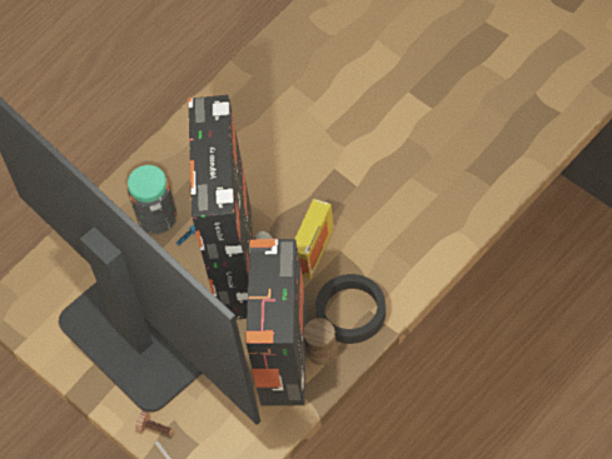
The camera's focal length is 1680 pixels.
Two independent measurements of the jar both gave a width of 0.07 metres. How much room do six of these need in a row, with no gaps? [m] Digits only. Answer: 0.42
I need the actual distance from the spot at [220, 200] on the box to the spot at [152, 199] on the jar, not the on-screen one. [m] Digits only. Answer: 0.34
